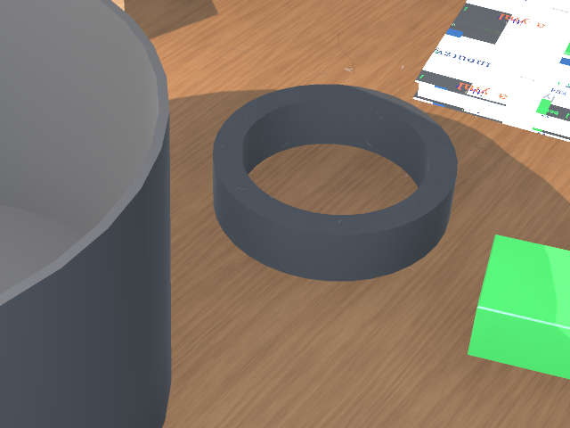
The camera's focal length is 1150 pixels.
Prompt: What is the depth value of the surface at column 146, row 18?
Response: 580 mm

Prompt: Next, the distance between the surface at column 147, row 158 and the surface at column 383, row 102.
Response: 201 mm

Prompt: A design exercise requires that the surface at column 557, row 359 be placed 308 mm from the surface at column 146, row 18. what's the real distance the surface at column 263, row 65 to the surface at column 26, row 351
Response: 295 mm

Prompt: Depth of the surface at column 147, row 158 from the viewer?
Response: 307 mm

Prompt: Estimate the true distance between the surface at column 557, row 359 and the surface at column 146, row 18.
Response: 286 mm

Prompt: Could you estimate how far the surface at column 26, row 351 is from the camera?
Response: 280 mm

